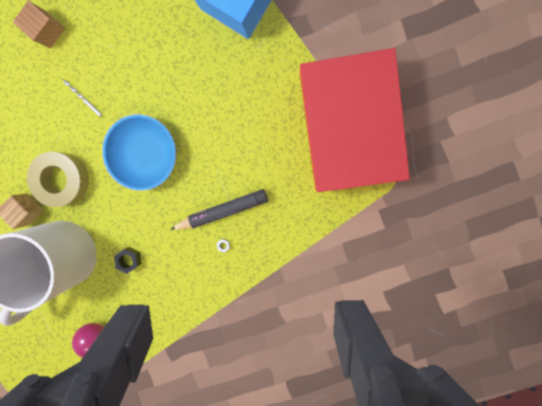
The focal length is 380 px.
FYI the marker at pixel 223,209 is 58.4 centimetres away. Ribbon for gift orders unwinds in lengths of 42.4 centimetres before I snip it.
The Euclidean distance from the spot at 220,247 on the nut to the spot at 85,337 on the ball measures 25.3 centimetres.
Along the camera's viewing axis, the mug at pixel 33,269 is 62.7 centimetres out.
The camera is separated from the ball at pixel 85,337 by 59.6 centimetres.
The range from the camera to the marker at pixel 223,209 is 58.4 centimetres.
